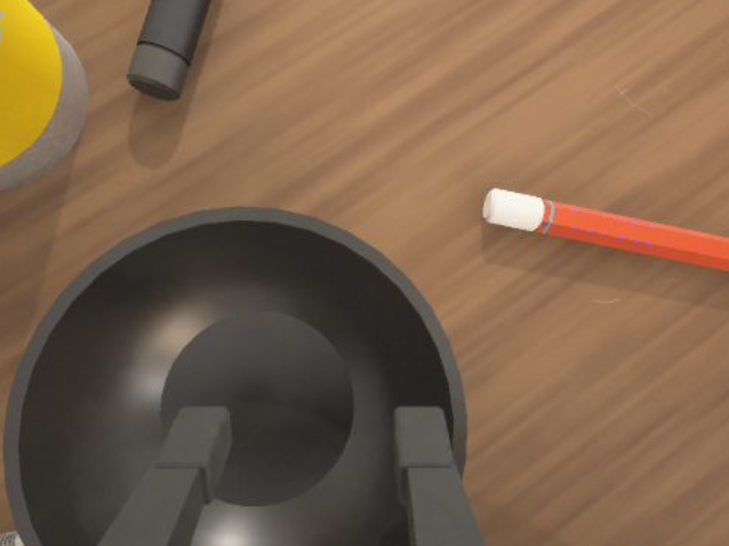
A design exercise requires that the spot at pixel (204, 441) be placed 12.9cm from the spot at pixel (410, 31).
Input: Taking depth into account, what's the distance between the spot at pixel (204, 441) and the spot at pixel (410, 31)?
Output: Approximately 12cm.
